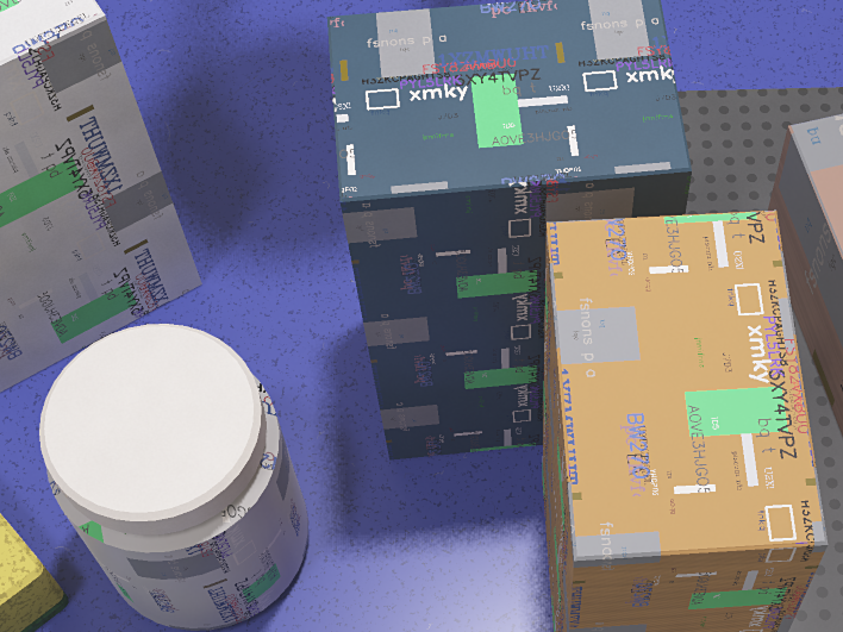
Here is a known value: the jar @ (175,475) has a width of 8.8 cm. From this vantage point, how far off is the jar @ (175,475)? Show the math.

Real size ~ 8.8 cm (as stated)
Endpoints: (82, 540), (274, 412)
Size in pixels = sqrt((274 - 82)**2 + (540 - 412)**2) = 231 px
Focal length ~ 1610 px
Depth = focal length * real size / size in pixels = 1610 * 8.8 / 231 = 61.3 cm
